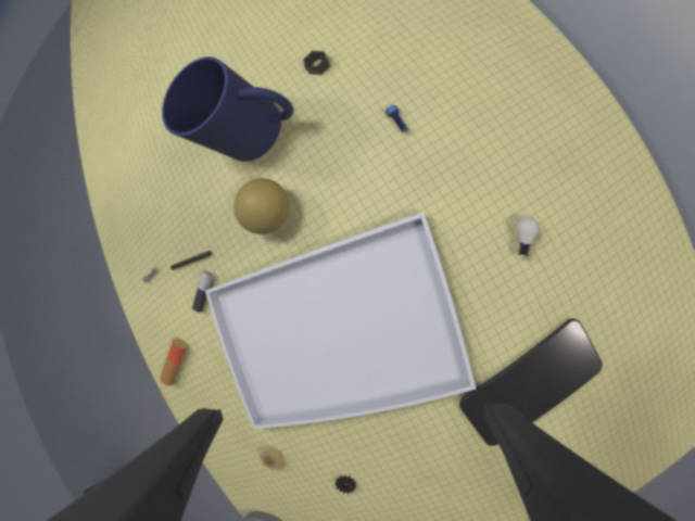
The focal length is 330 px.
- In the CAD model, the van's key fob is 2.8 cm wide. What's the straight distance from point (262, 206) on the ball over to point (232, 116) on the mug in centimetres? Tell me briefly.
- I'd say 8.8 cm.
